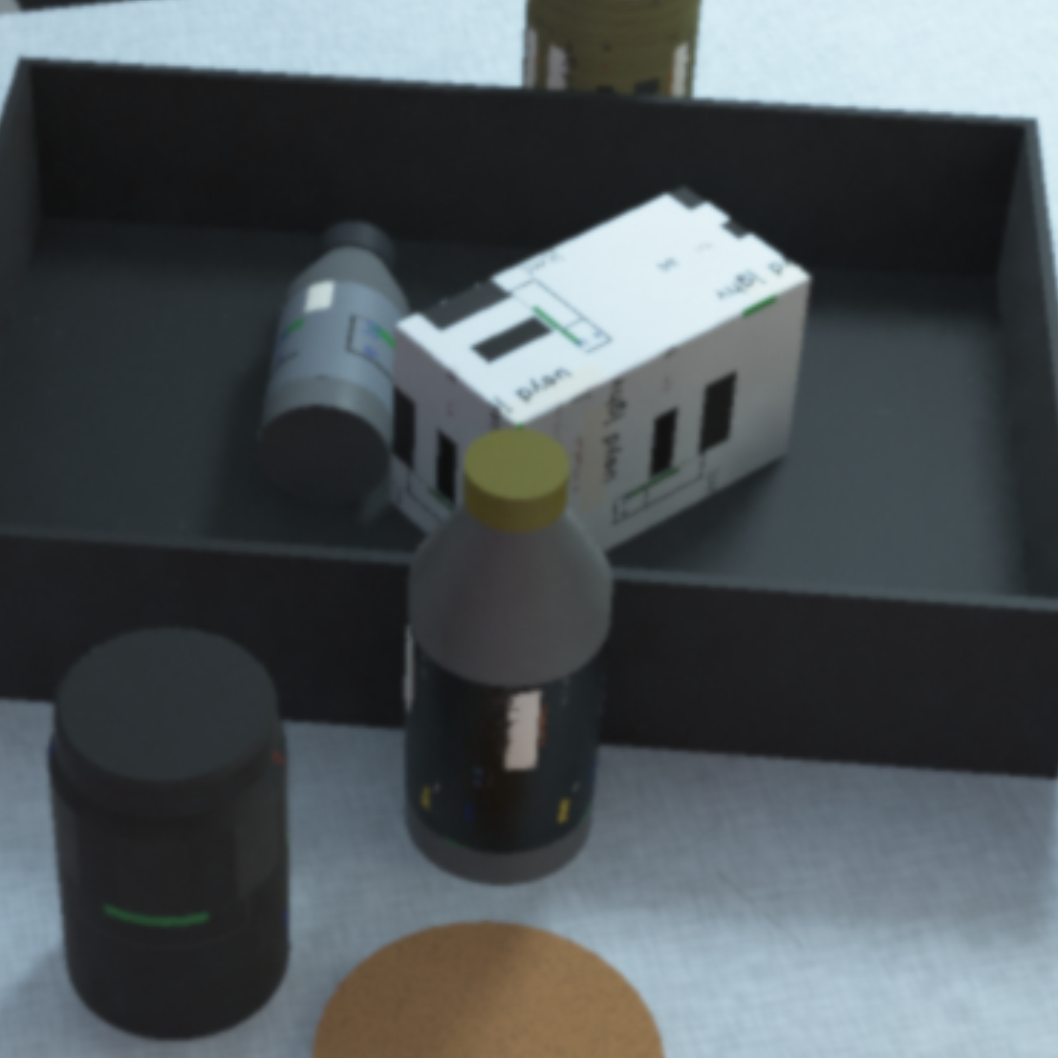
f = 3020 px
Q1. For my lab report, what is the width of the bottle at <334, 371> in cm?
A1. 4 centimetres.

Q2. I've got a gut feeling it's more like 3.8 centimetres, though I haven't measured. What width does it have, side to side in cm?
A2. 4 centimetres.

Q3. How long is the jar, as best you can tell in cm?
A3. 12.3 centimetres.

